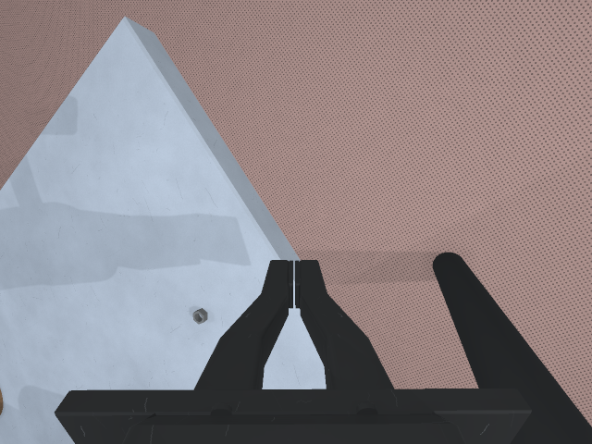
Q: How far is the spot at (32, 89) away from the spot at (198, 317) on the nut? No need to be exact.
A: about 69 in
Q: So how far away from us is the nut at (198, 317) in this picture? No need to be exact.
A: about 9 in
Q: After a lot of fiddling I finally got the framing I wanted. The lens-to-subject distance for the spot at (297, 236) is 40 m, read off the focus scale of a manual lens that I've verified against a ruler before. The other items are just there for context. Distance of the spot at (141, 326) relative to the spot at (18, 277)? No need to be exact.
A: about 6 in
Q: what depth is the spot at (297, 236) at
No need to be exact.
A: About 40 in, going by the photo. Is 40 m a typo?
